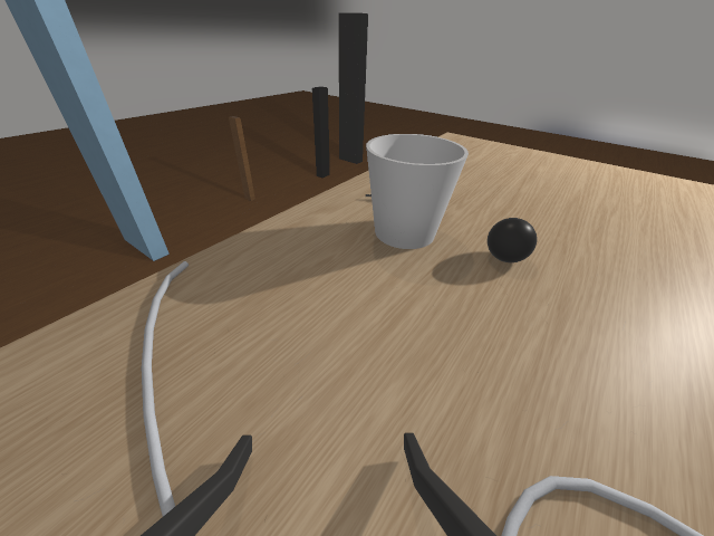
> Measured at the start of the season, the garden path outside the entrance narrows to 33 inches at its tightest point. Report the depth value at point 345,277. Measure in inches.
10.3
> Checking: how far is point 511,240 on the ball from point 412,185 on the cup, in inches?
3.7
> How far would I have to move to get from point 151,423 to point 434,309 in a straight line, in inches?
7.3
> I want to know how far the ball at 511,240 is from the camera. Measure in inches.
10.3
